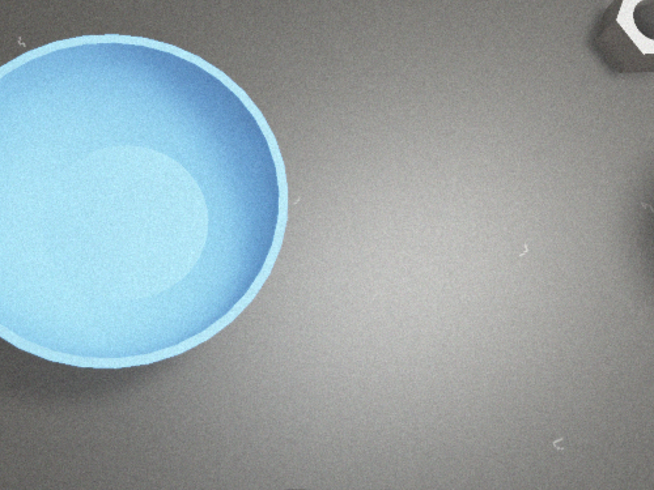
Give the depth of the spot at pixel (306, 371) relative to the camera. Roughly 24.9 centimetres.
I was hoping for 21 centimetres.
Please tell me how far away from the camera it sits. Roughly 24.9 centimetres.
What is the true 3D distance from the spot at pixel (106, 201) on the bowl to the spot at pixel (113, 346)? Roughly 5.9 centimetres.
